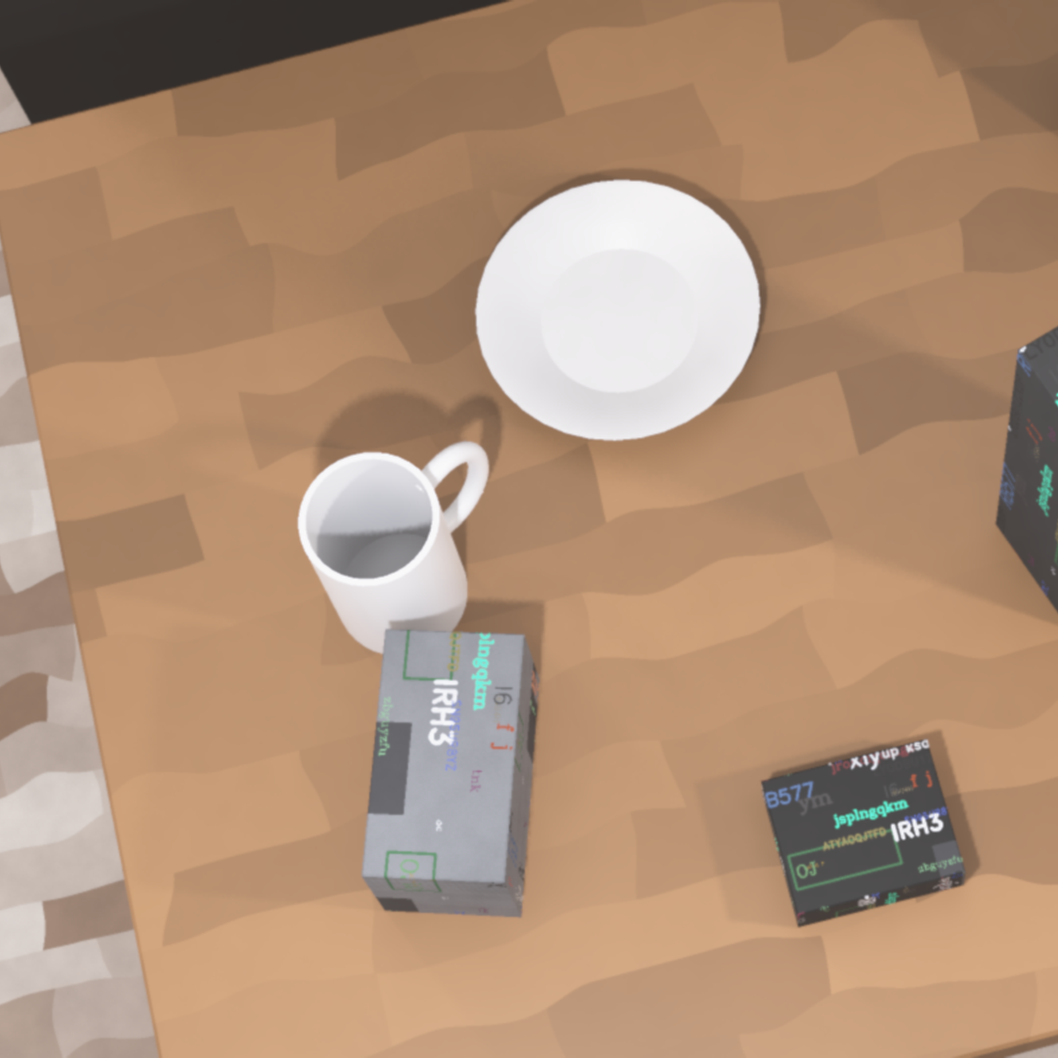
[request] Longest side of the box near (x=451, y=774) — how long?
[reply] 0.4 feet
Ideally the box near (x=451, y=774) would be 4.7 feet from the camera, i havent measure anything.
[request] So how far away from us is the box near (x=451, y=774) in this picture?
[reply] 4.5 feet
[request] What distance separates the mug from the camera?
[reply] 4.8 feet
